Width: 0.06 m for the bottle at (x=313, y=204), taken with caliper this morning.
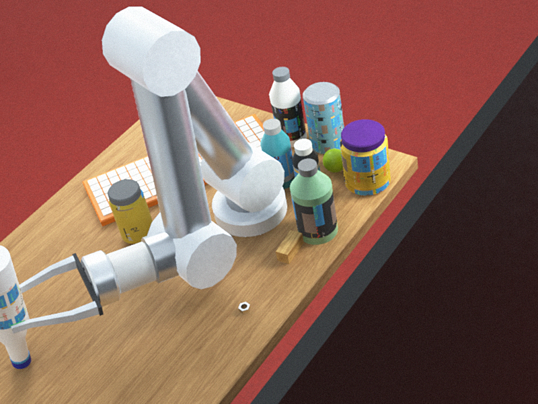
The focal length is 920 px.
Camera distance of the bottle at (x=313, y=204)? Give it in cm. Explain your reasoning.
True span ≈ 6.0 cm (from the question)
Edge pixels: (293, 205), (333, 198)
Apparent span = √((333 − 293)² + (205 − 198)²) = 41 px
Distance = focal length × true span / apparent span = 920 × 6.0 / 41 = 134.6 cm
